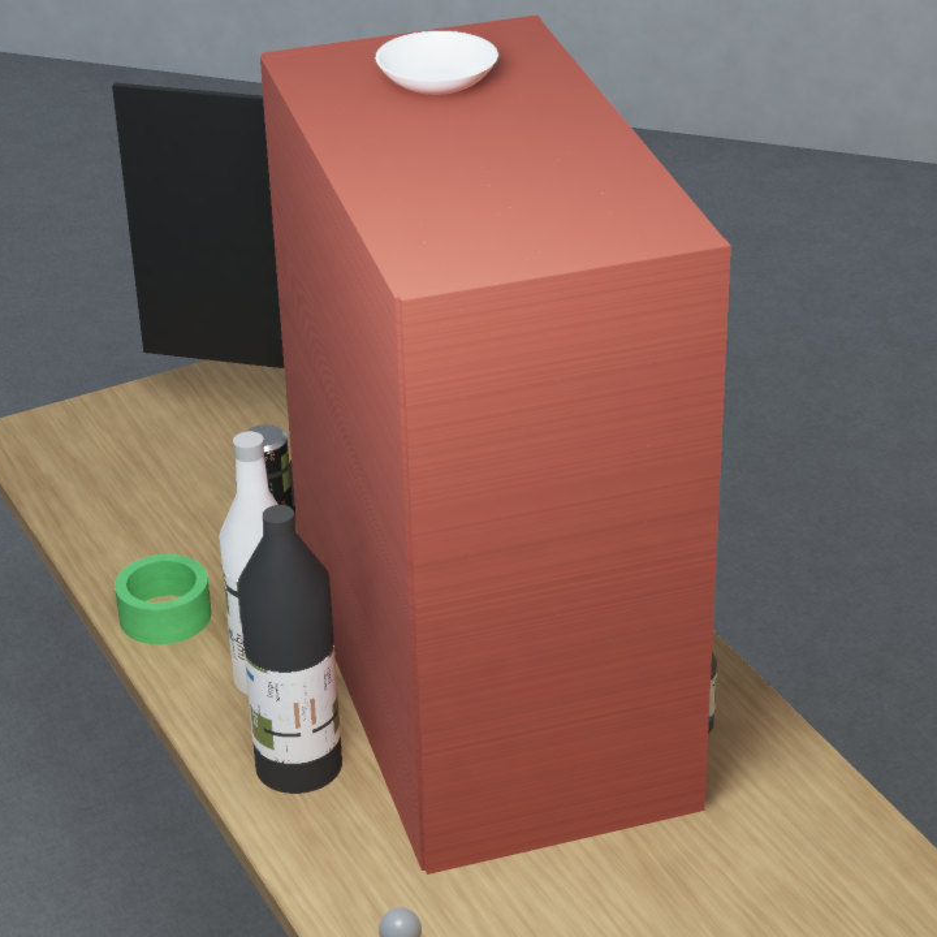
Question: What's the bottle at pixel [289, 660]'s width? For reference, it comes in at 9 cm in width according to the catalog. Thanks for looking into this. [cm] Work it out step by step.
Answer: Actual size ≈ 9.0 cm, as given
No estimate is needed, so the answer is 9.0 cm.
